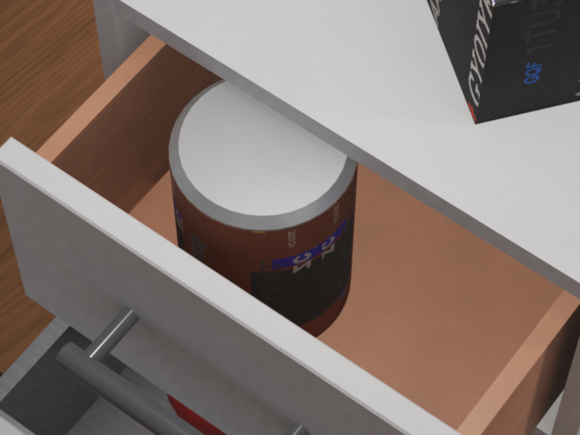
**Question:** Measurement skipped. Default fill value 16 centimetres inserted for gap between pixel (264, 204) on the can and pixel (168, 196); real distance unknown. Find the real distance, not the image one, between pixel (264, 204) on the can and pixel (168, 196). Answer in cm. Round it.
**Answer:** 14 centimetres

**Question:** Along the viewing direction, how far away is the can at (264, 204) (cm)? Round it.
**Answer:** 70 centimetres

